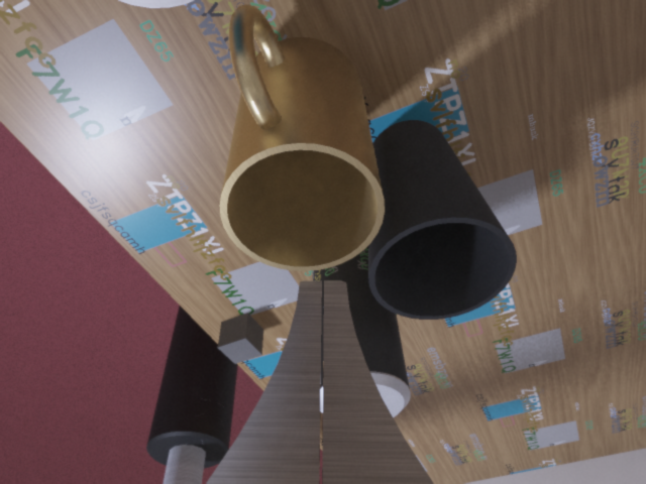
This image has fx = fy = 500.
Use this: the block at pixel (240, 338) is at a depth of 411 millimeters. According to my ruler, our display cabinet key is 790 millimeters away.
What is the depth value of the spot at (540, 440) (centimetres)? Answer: 60.9 centimetres.
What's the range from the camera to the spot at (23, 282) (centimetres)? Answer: 136.3 centimetres.
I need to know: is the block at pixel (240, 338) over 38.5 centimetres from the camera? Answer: Yes.
